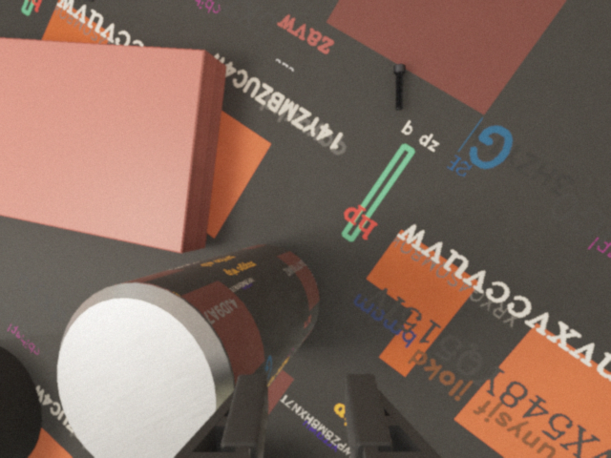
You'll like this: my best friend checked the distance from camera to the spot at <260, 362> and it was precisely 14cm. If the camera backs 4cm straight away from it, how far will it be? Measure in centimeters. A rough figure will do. 18cm
